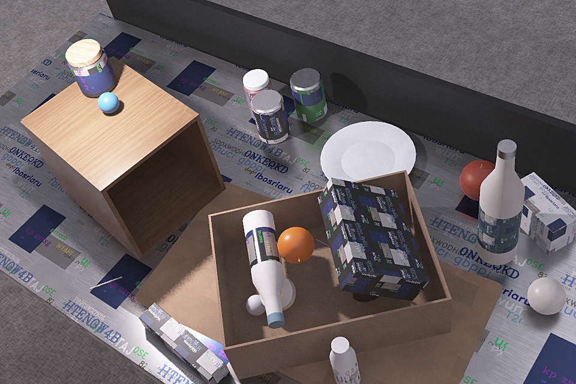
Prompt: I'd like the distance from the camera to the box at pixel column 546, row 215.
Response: Its depth is about 1.37 m.

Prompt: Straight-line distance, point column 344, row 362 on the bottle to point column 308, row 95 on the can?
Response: It's about 0.67 m.

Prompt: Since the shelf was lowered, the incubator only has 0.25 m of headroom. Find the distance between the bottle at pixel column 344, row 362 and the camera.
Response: 1.22 m, roughly.

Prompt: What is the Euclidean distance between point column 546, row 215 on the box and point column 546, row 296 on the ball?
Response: Roughly 0.17 m in a straight line.

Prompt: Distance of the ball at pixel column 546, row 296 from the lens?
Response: The ball at pixel column 546, row 296 sits about 1.28 m away.

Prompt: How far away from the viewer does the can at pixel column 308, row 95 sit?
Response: Its depth is about 1.65 m.

